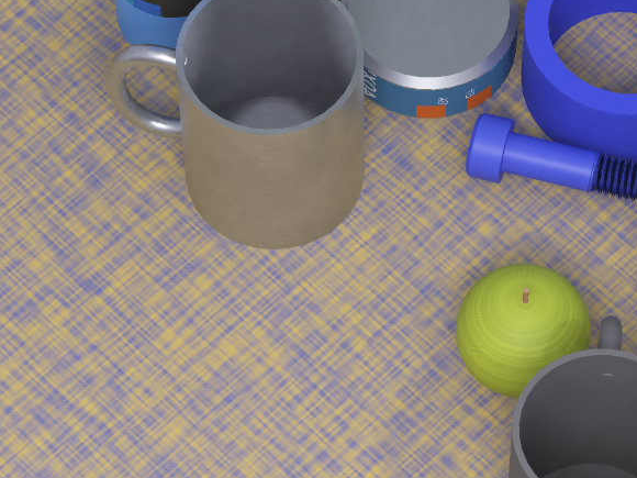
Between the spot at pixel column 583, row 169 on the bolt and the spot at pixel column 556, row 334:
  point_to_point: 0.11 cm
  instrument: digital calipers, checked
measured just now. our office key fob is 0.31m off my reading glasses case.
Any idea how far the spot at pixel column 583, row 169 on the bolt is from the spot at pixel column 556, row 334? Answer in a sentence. About 0.11m, going by the photo. Is 0.11 cm a typo?
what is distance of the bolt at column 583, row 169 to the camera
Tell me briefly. Roughly 1.81m.
